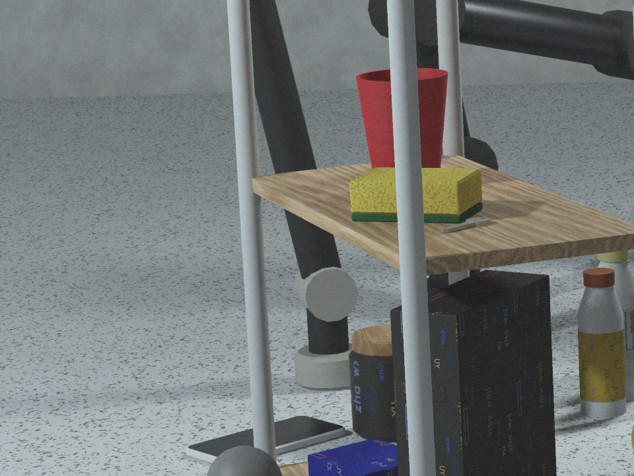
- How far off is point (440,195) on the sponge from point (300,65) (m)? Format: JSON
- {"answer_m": 2.69}
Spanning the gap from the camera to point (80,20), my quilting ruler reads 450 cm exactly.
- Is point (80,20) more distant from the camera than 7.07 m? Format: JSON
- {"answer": false}
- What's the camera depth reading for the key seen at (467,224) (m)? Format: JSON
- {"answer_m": 1.91}
